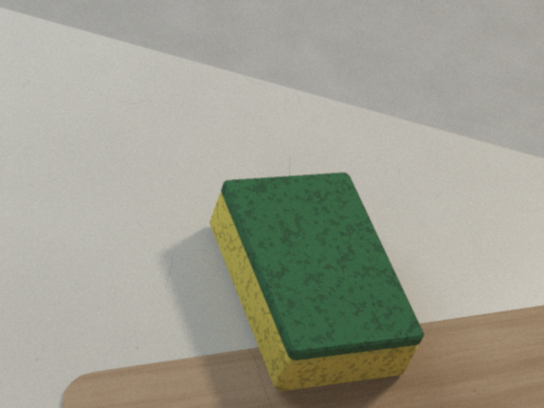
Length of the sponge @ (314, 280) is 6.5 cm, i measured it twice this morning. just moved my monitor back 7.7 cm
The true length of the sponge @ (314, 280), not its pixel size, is 6.5 cm.
